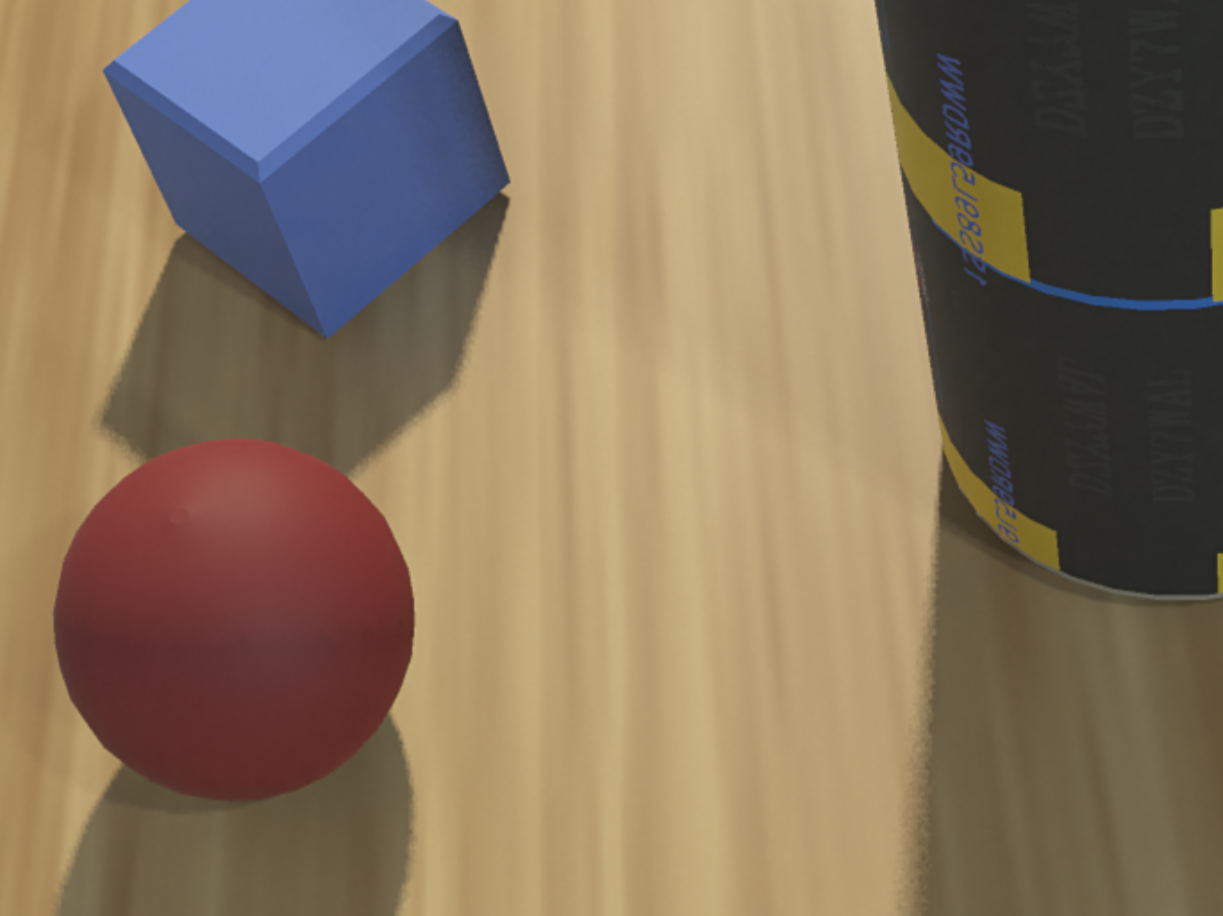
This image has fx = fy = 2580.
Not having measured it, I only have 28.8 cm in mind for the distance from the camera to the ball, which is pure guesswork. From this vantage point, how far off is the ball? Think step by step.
Physical span ≈ 3.8 cm
Edges: (106, 749), (361, 494)
Apparent span = sqrt((361 - 106)^2 + (749 - 494)^2) = 361 px
Distance from the camera = focal length * physical span / apparent span = 2580 * 3.8 / 361 = 27.2 cm
